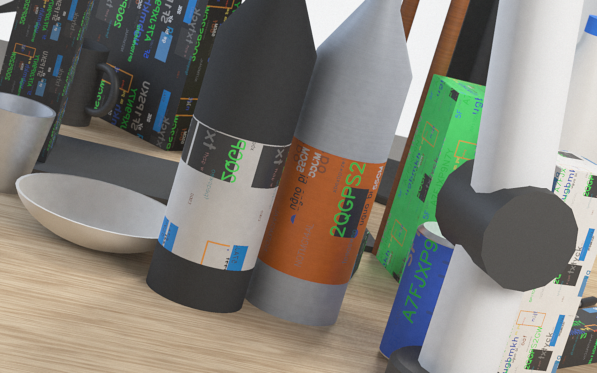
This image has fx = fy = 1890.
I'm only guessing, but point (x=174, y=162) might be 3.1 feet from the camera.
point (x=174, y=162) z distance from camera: 6.8 feet
